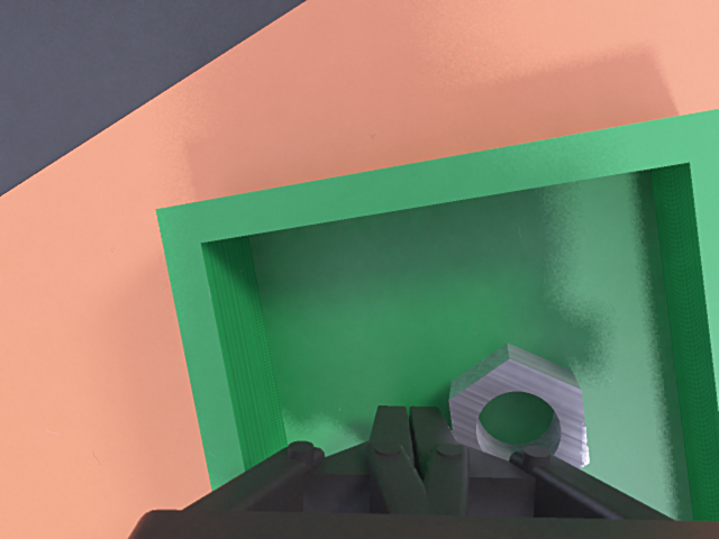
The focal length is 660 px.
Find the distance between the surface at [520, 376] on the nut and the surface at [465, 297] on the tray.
Roughly 0.9 inches.
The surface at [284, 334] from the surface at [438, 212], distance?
I'd say 1.8 inches.
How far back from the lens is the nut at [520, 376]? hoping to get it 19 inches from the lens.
Roughly 5.1 inches from the viewpoint.
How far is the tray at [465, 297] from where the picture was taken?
About 5.6 inches from the camera.
